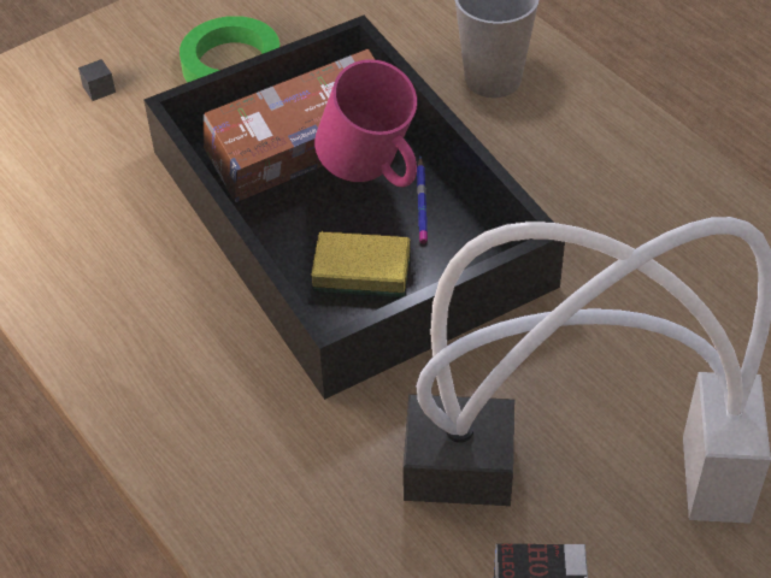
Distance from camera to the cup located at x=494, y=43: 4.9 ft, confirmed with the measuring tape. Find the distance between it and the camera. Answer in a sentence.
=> The stated value is 4.9 ft.
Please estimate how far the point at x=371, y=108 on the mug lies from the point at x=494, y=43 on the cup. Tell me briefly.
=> Straight line: 0.5 ft.
